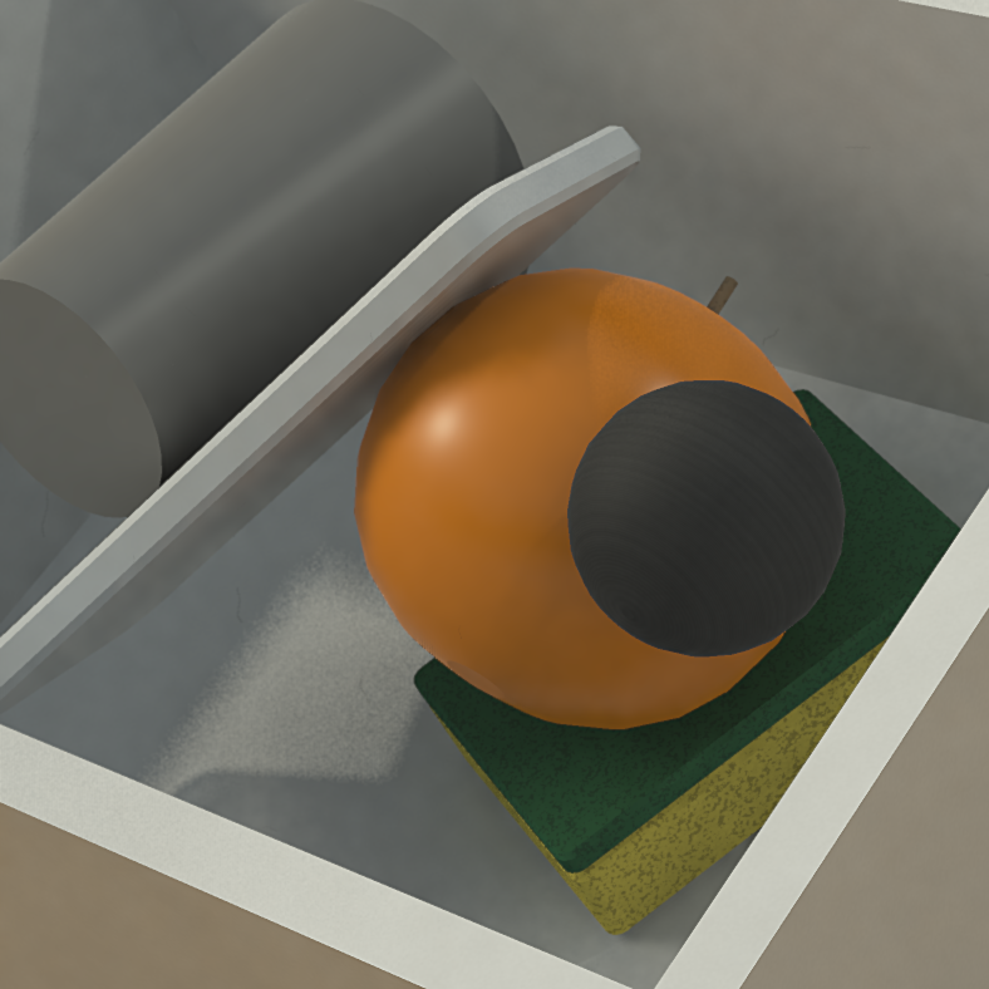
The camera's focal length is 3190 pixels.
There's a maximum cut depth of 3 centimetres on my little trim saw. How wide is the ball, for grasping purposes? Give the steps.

Distance ≈ 48.3 cm
Edges: (582, 456), (828, 579)
Size in pixels = sqrt((828 - 582)^2 + (579 - 456)^2) = 275 px
Actual size = distance * size in pixels / focal length = 48.3 * 275 / 3190 = 4.2 cm
